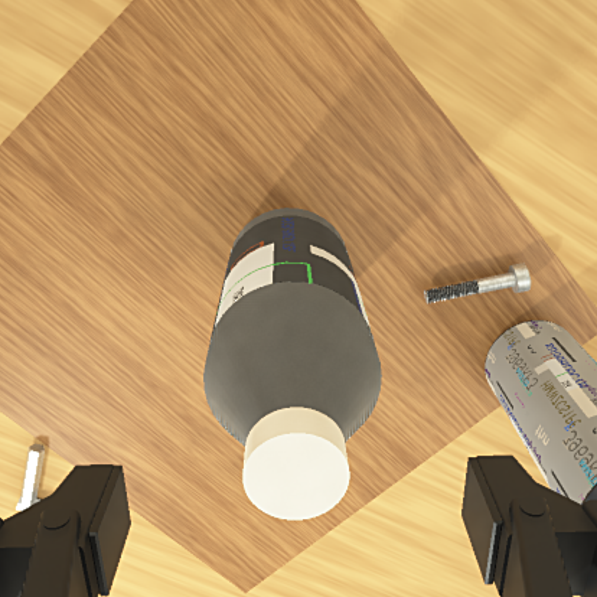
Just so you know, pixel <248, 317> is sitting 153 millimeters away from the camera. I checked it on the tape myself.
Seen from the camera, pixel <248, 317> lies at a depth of 153 millimeters.
